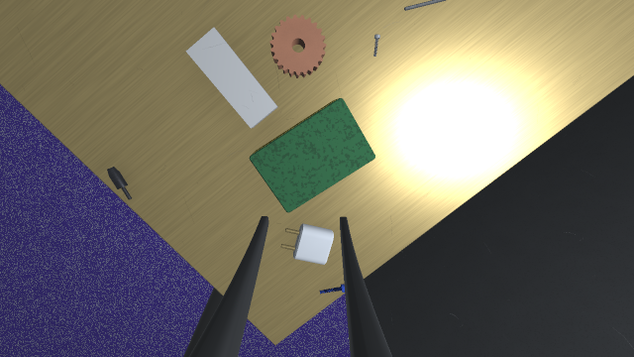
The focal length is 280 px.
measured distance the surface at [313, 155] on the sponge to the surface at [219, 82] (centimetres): 11
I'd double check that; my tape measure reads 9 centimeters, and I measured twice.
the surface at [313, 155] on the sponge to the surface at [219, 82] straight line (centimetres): 9
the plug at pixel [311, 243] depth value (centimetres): 25
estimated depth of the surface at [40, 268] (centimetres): 93
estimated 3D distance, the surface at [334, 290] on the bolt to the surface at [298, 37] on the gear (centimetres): 23
